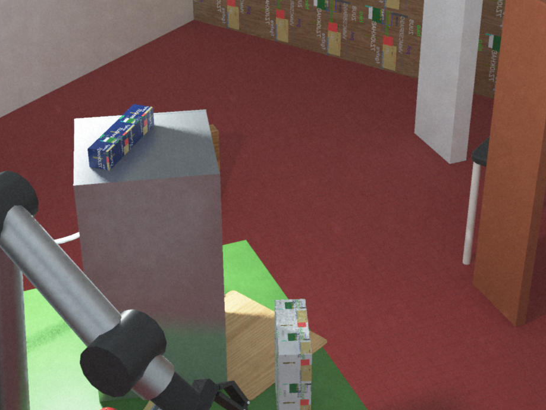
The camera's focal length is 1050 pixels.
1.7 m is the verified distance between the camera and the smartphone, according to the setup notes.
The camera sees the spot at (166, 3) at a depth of 5.8 m.
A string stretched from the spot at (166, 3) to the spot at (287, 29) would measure 0.7 m.
